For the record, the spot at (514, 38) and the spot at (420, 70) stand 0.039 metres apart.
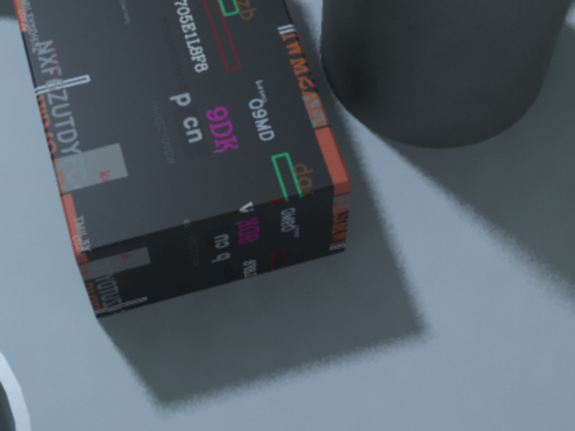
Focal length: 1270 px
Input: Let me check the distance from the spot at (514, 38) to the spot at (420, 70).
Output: 0.039 metres
